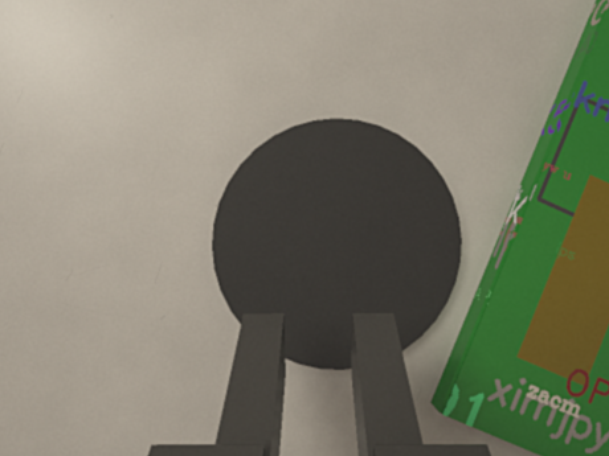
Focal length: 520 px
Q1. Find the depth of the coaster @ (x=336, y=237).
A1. ~18cm

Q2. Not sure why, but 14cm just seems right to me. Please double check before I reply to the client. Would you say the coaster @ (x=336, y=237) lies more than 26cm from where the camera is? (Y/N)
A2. N

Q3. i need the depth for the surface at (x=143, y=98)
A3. ~18cm

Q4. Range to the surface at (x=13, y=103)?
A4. ~17cm

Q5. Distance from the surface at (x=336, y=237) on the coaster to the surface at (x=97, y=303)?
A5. ~8cm

